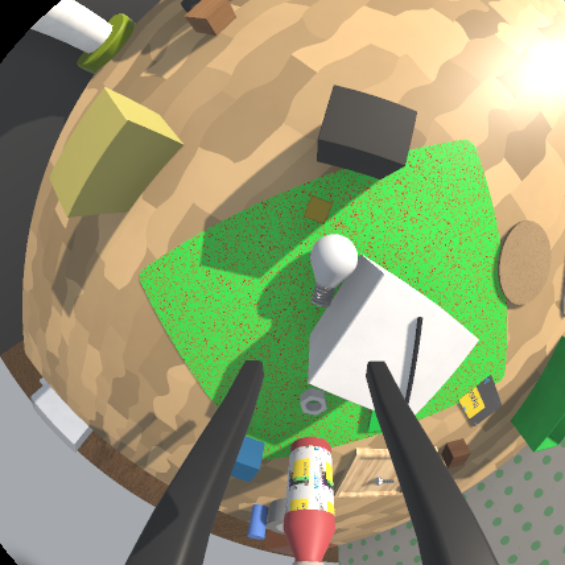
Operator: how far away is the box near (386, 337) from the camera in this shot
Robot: About 13.7 cm
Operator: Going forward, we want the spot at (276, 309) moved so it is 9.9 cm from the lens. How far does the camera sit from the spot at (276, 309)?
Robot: About 22 cm
